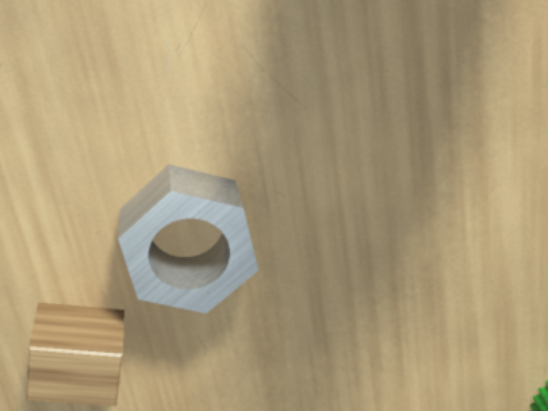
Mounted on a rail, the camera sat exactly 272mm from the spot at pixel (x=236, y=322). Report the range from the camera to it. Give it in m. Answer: 0.272 meters.
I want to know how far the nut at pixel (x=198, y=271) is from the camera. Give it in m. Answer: 0.249 meters.
